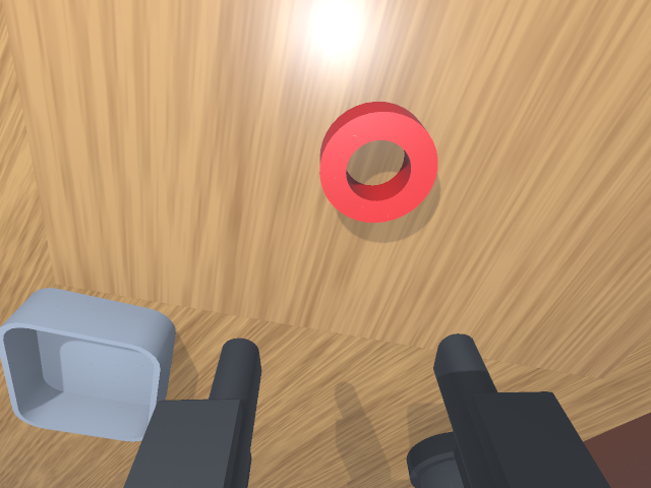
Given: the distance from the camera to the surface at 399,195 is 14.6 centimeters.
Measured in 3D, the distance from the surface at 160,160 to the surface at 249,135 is 3.9 centimeters.
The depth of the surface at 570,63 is 13.3 centimeters.
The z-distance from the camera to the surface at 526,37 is 12.9 centimeters.
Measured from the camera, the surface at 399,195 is 14.6 centimeters away.
